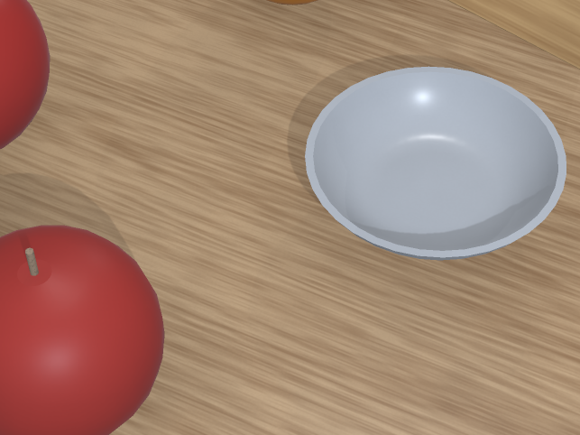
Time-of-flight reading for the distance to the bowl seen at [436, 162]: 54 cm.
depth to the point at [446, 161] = 54 cm.
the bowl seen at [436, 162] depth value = 54 cm.
